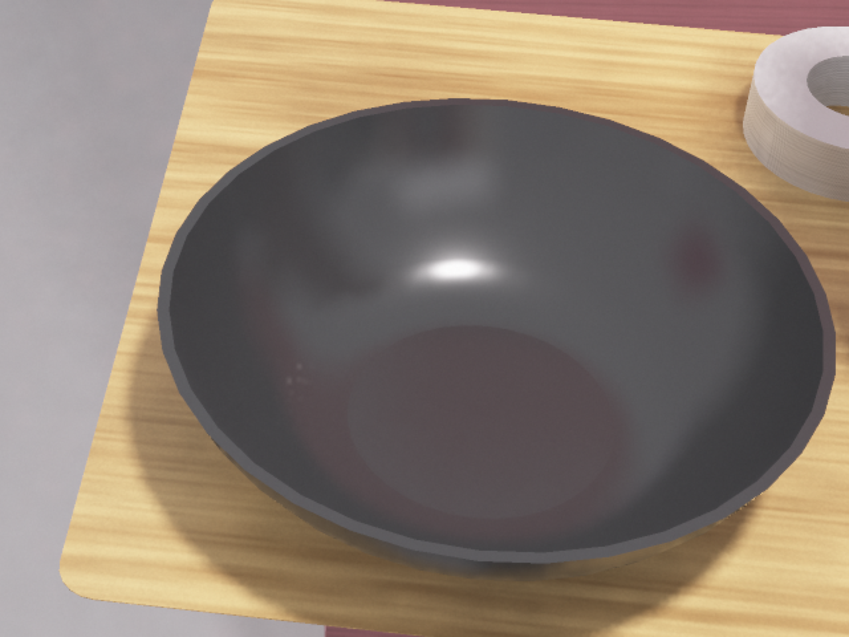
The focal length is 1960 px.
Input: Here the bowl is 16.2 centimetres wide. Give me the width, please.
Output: According to the information above, 16.2 centimetres.
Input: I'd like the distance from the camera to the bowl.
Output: The depth is 52.9 centimetres.
